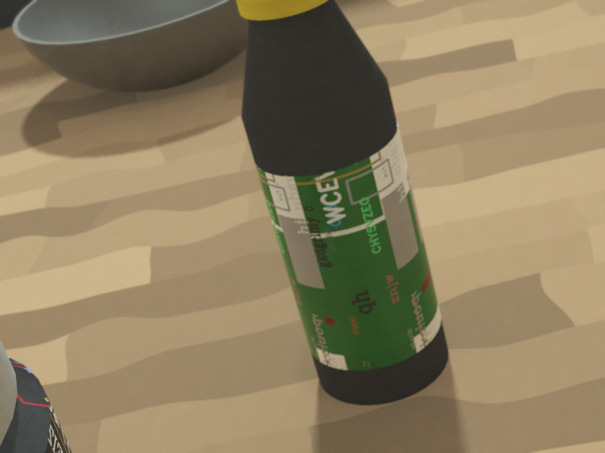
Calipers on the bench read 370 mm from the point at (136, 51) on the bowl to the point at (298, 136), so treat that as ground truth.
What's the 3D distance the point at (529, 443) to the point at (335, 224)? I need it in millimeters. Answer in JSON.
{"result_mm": 104}

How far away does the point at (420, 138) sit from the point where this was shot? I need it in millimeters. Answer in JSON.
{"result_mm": 645}

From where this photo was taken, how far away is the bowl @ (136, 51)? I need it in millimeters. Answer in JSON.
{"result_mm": 742}

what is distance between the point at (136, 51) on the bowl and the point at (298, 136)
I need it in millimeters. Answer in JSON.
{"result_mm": 370}

